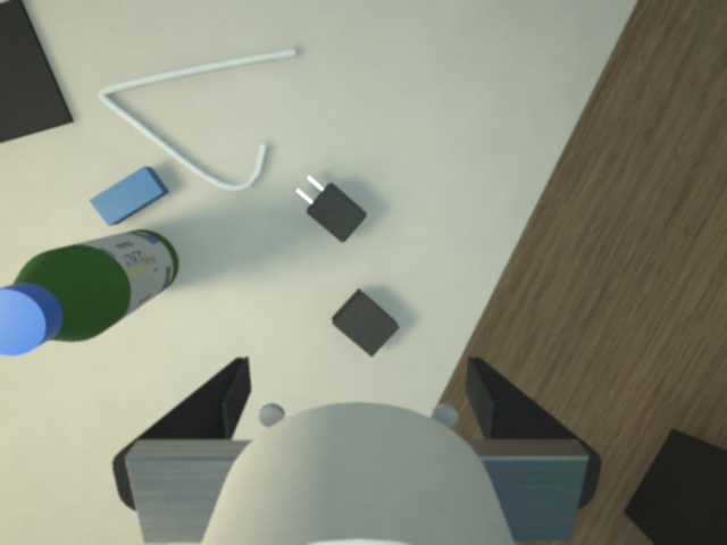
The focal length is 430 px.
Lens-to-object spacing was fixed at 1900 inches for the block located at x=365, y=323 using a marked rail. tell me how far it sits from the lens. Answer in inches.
It looks closer to 13.5 inches, so I'd double-check that 1900 inches.
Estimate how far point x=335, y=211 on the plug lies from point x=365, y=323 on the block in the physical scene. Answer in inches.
About 3.6 inches
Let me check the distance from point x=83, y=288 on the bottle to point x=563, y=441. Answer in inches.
About 8.7 inches
